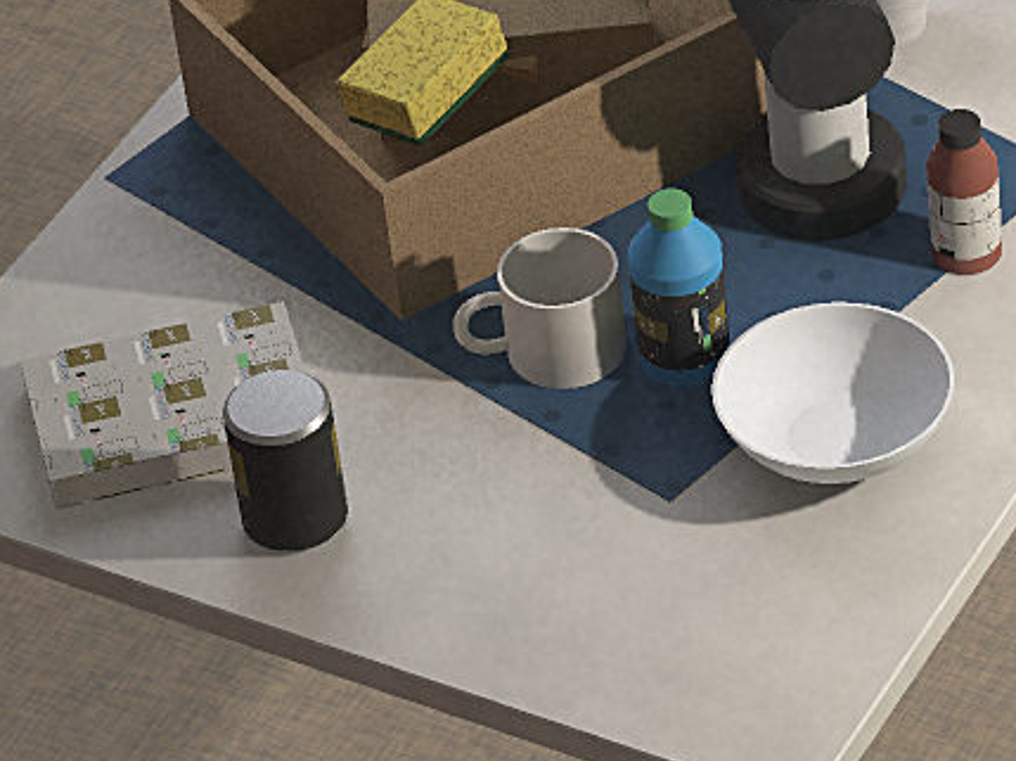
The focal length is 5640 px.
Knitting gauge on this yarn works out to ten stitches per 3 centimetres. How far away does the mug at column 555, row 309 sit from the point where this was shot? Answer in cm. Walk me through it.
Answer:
True span ~ 10.2 cm
Edges: (498, 274), (626, 341)
Span in pixels = sqrt((626 - 498)**2 + (341 - 274)**2) = 144 px
Depth = focal length * true span / span in pixels = 5640 * 10.2 / 144 = 399.5 cm
